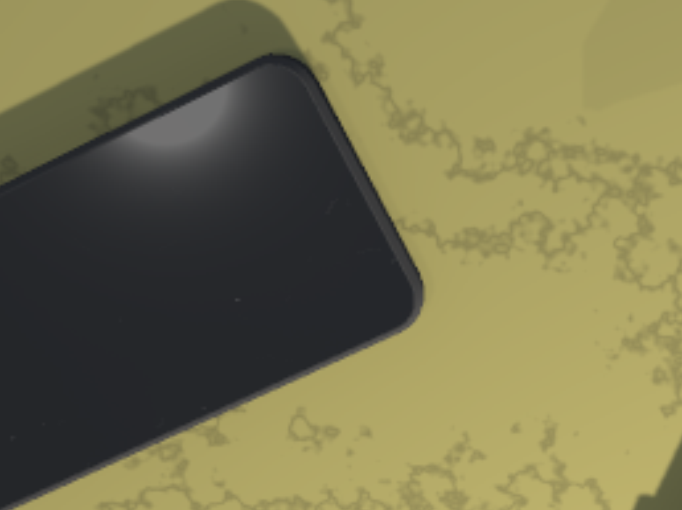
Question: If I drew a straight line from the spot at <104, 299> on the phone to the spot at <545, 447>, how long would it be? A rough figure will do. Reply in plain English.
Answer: About 11 cm, straight-line.

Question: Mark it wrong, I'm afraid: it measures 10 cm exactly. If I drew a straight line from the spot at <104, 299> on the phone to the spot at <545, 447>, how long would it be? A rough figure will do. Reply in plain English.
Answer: It comes to 10 cm.

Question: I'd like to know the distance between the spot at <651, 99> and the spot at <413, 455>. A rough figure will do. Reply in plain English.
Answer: 9 cm

